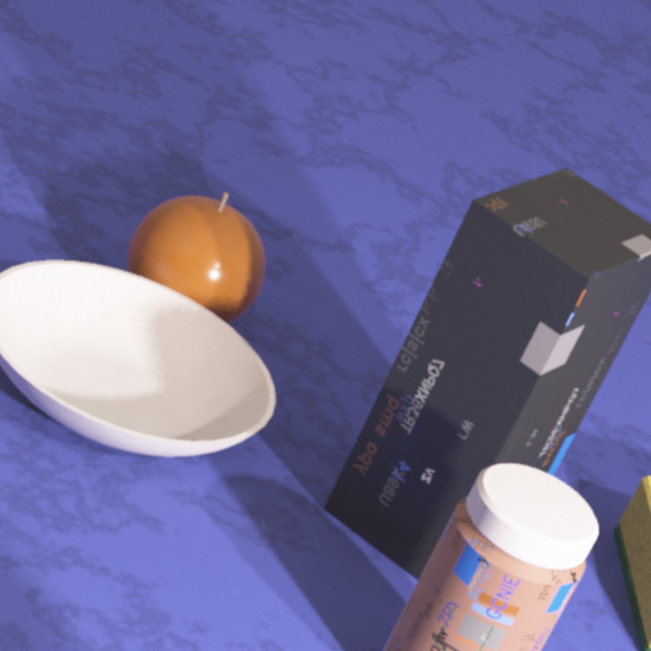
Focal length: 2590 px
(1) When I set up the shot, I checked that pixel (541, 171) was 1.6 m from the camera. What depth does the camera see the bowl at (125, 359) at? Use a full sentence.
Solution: Measured from the camera, the bowl at (125, 359) is 1.202 m away.
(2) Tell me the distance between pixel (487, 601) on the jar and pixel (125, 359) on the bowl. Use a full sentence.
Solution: As the crow flies, pixel (487, 601) on the jar to pixel (125, 359) on the bowl is 0.26 m.
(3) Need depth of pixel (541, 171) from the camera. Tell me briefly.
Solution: The range from the camera to pixel (541, 171) is 1.6 m.
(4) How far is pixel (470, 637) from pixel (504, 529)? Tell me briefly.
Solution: The distance from pixel (470, 637) to pixel (504, 529) is 0.049 m.
